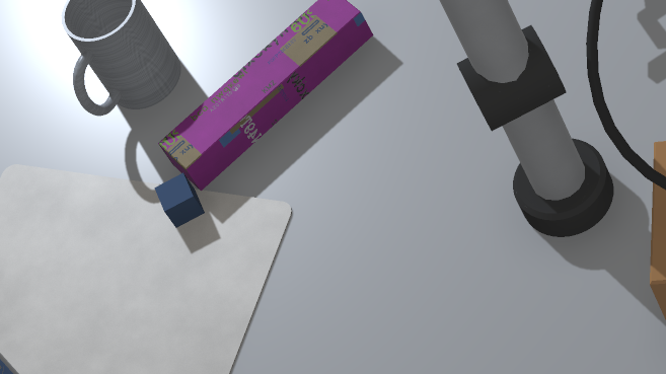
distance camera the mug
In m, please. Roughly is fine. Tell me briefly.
About 2.2 m.

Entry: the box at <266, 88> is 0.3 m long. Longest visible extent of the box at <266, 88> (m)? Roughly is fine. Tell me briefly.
From what you told me, 0.3 m.

